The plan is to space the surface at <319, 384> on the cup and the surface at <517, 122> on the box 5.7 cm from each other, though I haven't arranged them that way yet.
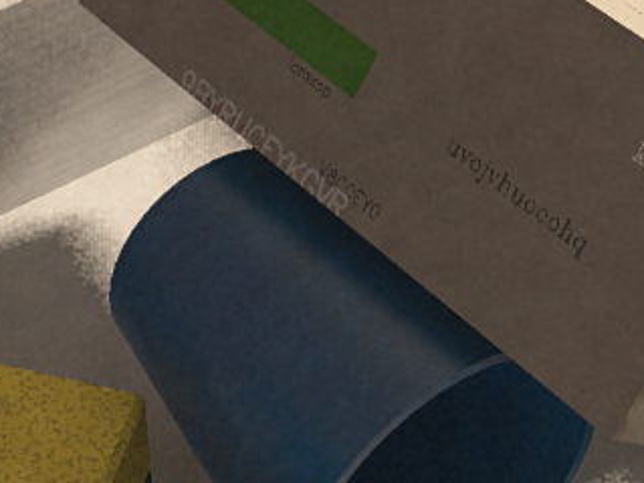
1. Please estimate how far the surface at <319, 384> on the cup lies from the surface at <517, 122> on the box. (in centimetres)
Approximately 7.2 cm.
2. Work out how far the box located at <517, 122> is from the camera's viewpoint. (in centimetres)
I'd estimate 50.2 cm.
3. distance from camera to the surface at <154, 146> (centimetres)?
Somewhere near 68 cm.
